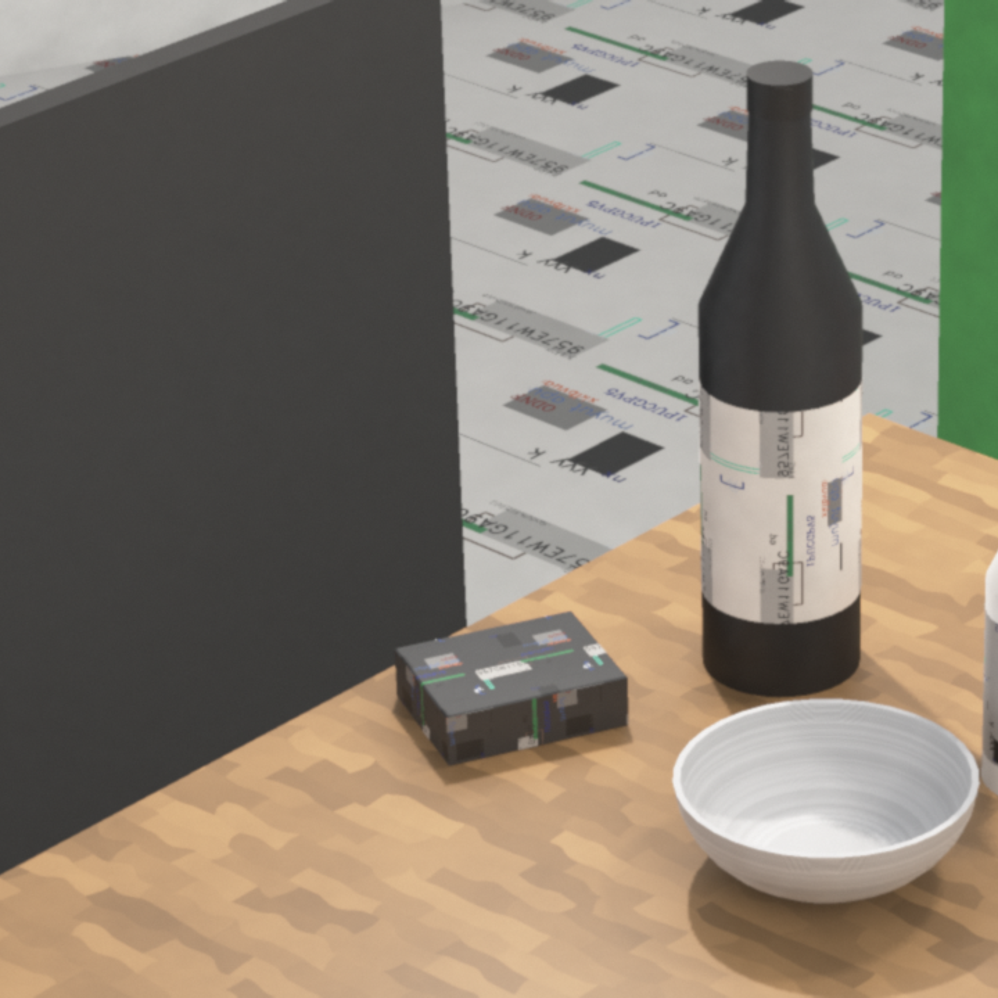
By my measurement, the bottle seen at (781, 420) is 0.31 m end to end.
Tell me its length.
0.31 m.
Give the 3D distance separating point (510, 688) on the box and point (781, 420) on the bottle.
0.18 m.
